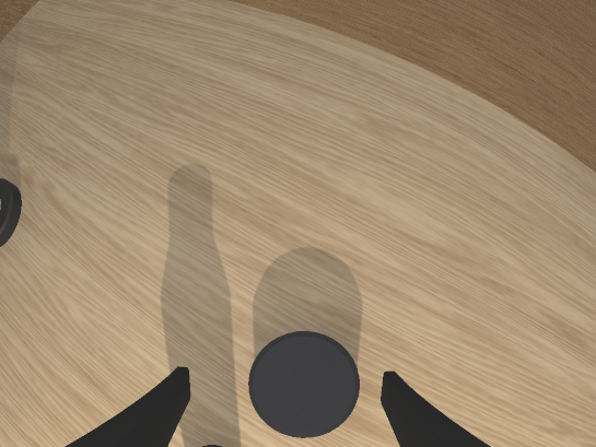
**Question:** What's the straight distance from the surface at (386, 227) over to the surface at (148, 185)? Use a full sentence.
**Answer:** The surface at (386, 227) and the surface at (148, 185) are 239 millimeters apart.

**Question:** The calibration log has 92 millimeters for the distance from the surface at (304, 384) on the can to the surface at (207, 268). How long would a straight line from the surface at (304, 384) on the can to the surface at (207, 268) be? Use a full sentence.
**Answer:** A straight line from the surface at (304, 384) on the can to the surface at (207, 268) would be 92 millimeters long.

